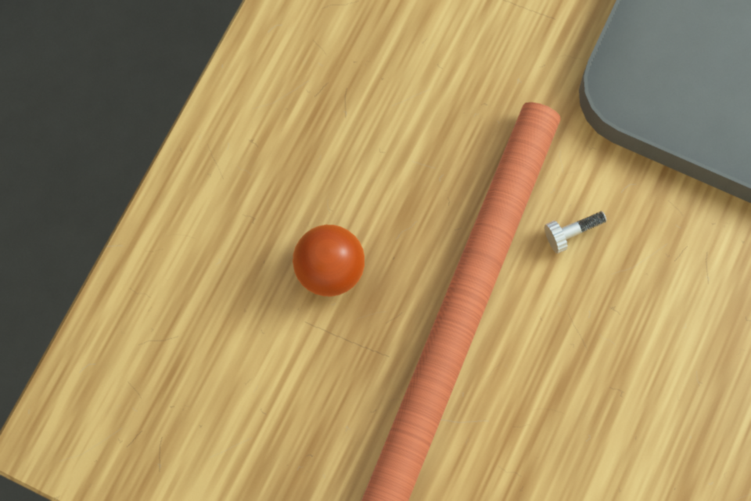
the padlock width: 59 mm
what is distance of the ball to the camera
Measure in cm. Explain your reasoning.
Real size ≈ 4.2 cm
Opposite edges: (292, 260), (364, 260)
Apparent size = 364 - 292 = 72 px
Focal length ≈ 1390 px
Depth = focal length · real size / apparent size = 1390 · 4.2 / 72 = 81.1 cm
